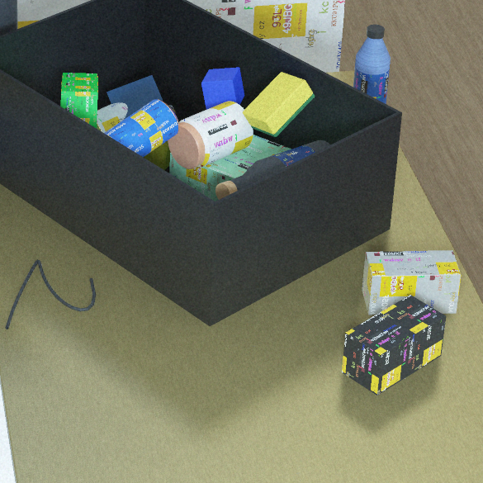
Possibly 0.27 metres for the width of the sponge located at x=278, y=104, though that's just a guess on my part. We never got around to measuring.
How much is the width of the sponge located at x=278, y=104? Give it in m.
0.07 metres
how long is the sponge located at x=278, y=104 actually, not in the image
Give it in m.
0.11 metres
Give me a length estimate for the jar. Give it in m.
0.13 metres
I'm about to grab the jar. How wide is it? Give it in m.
0.08 metres
